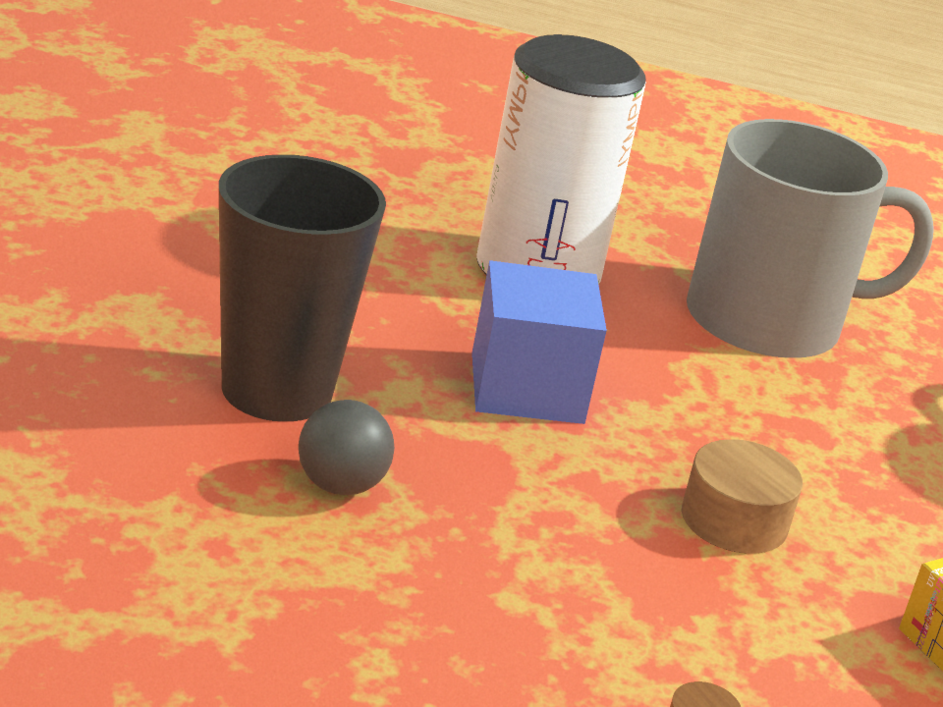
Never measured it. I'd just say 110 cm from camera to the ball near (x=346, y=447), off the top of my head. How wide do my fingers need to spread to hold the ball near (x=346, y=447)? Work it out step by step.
Depth ≈ 78.7 cm
Endpoints: (298, 447), (394, 447)
Span in the image = 394 - 298 = 96 px
Focal length ≈ 1910 px
Physical span = depth * span in the image / focal length = 78.7 * 96 / 1910 = 4.0 cm
